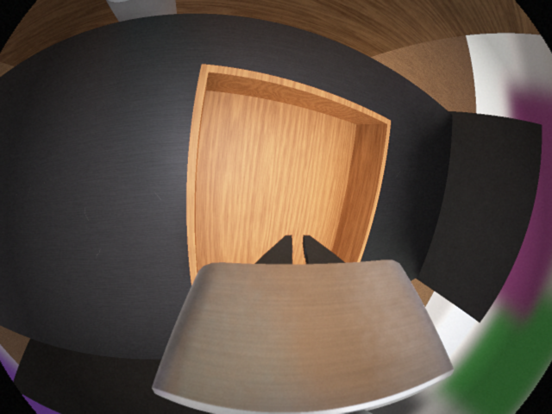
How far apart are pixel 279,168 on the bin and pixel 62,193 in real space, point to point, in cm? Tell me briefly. My estimate is 27.4 cm.
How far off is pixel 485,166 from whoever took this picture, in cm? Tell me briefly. It's about 29.3 cm away.
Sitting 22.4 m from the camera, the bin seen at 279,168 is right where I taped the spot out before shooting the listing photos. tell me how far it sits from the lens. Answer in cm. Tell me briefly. That 22.4 m doesn't fit this picture. I'd estimate 22.4 cm.
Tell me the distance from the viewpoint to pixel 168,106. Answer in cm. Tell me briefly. Looks like 16.2 cm.
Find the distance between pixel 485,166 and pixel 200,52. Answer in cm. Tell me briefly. The distance is about 64.2 cm.
